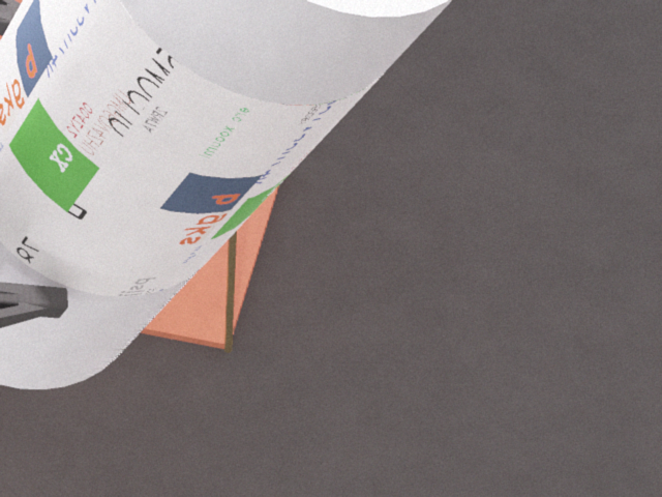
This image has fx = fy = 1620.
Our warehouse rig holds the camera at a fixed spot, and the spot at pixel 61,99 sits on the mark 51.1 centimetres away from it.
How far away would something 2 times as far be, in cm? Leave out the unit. 102.2
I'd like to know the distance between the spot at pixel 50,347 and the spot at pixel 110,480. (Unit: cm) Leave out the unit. 148.5
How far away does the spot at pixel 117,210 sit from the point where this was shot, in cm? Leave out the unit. 53.6
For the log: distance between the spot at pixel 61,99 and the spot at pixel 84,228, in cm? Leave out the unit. 5.5
